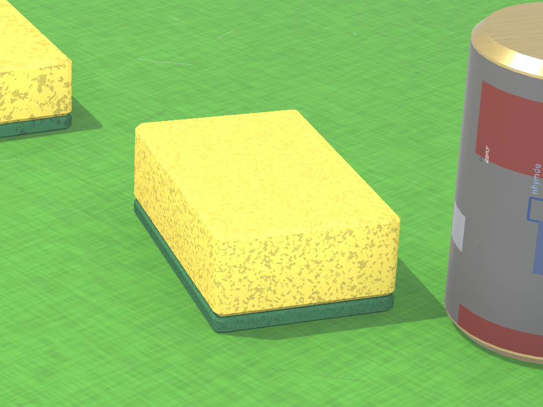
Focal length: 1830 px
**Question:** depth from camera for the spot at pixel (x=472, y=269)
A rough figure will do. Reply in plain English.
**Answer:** Its depth is about 63 centimetres.

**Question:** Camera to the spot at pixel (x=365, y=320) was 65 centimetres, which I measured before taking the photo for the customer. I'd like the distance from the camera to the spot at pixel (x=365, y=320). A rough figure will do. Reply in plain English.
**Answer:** I'll go with the given 65 centimetres.

